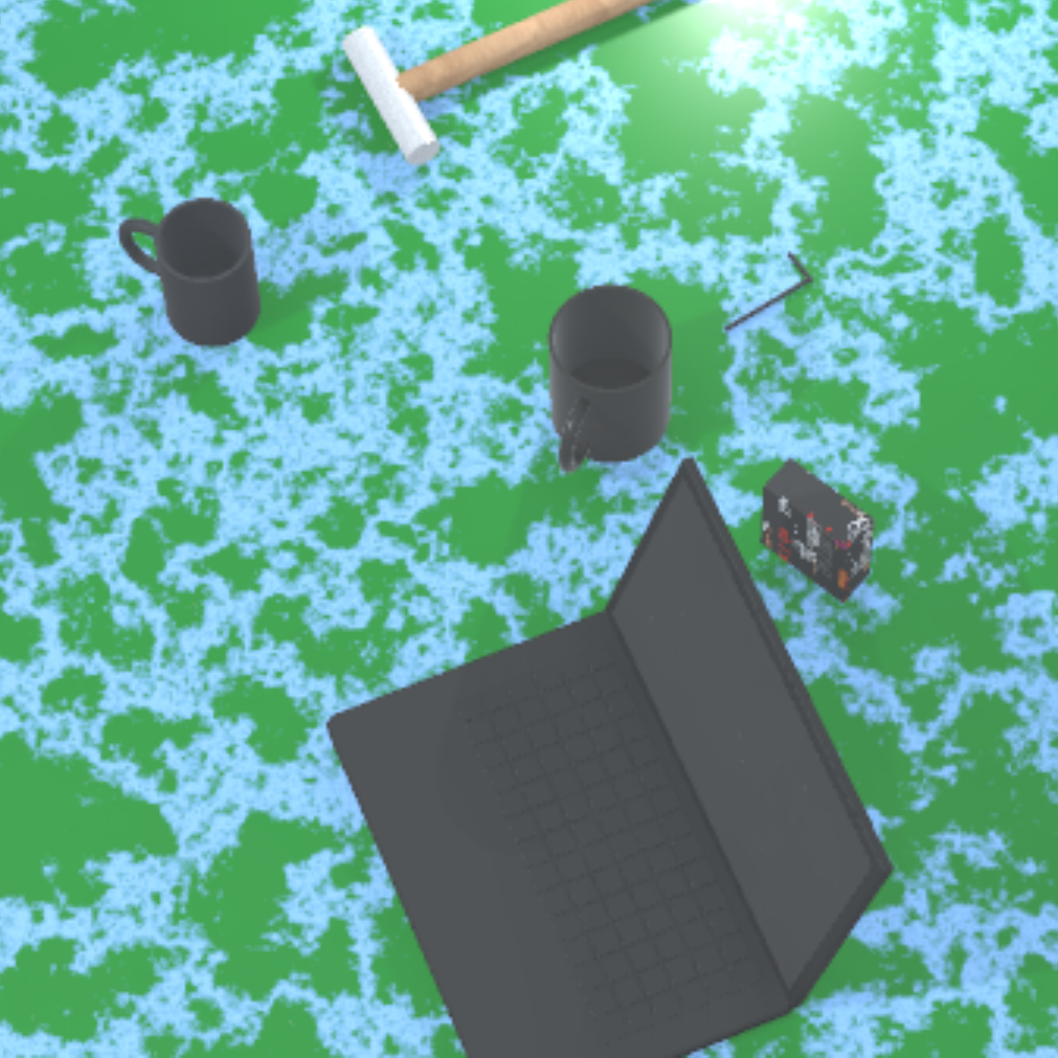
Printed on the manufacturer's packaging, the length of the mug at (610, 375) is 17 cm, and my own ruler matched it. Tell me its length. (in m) 0.17 m
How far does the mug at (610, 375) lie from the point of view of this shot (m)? approx. 4.42 m
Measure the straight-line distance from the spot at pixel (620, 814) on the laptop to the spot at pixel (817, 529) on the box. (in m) approx. 0.32 m
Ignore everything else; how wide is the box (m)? approx. 0.12 m
